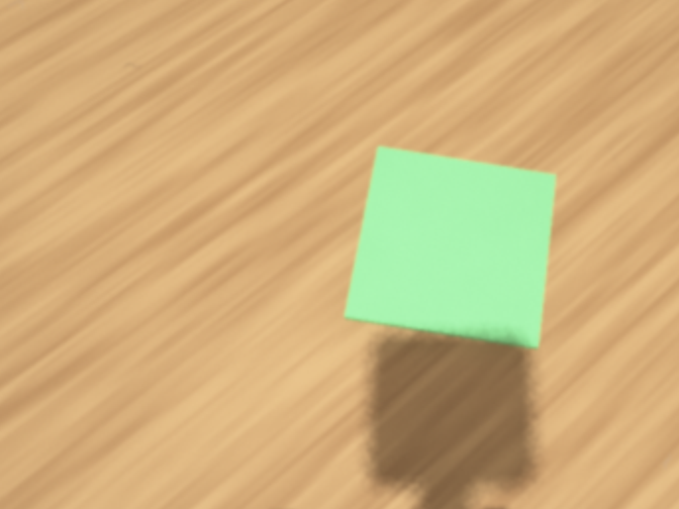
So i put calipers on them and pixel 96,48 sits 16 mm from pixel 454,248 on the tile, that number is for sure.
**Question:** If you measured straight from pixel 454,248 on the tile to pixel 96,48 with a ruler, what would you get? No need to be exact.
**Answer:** It looks closer to 16 centimetres, so I'd double-check that 16 mm.

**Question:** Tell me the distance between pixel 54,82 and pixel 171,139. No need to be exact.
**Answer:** About 5 centimetres apart.

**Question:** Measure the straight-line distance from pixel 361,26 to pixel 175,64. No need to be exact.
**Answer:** My estimate is 7 centimetres.

